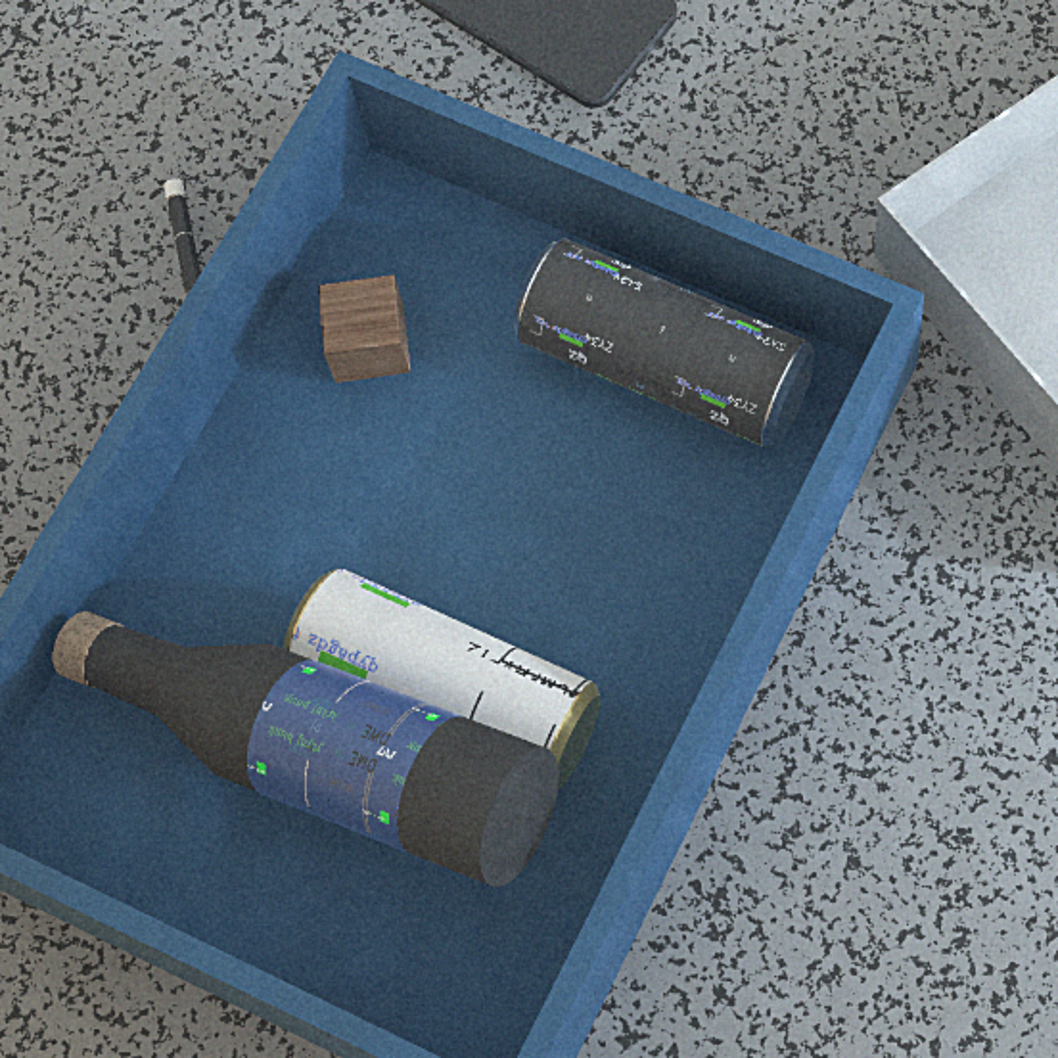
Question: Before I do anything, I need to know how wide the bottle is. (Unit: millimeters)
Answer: The true width of the bottle is 58 mm.

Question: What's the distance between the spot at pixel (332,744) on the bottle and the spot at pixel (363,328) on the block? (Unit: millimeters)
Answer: The Euclidean distance from the spot at pixel (332,744) on the bottle to the spot at pixel (363,328) on the block measures 221 mm.

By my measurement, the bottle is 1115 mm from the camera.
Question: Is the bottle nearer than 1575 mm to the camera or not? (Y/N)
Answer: Y

